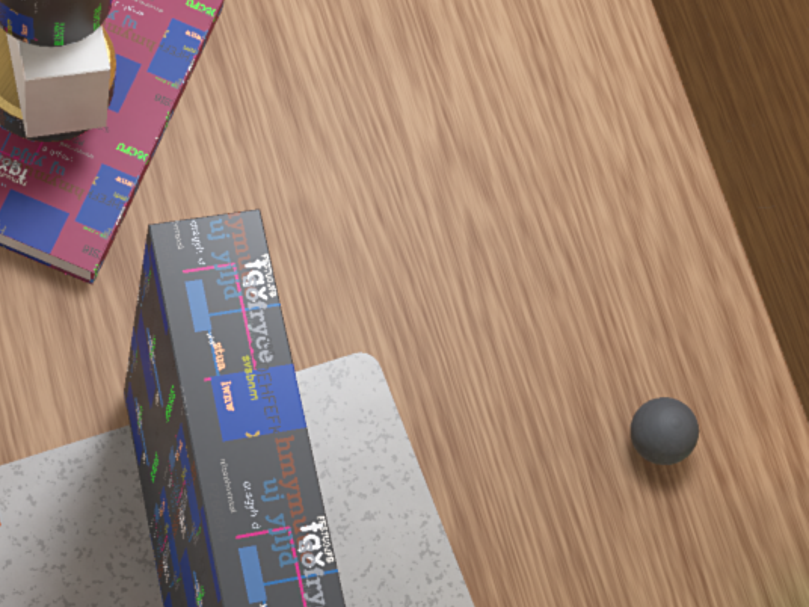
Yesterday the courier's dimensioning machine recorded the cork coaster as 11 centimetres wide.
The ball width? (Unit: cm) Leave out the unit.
4.1
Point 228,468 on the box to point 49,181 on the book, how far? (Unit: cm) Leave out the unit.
36.2
